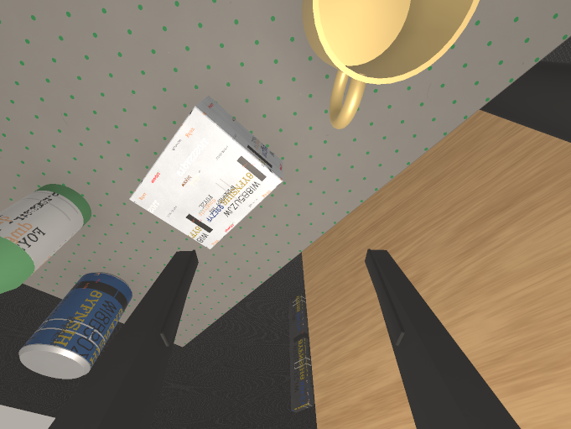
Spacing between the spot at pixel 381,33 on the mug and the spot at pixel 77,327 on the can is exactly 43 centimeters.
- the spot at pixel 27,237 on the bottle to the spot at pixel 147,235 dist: 11 centimeters
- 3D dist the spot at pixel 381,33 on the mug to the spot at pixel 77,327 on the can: 43 centimeters
